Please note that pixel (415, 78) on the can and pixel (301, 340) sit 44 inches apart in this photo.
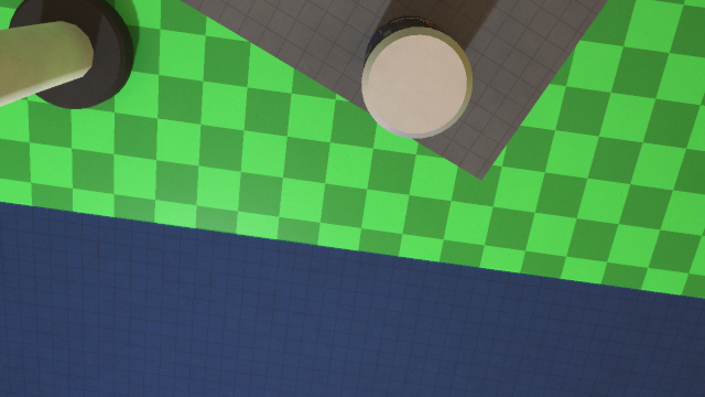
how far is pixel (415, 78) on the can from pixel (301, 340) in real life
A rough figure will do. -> From what you told me, 44 inches.
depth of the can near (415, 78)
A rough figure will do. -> The camera is 14 inches from the can near (415, 78).
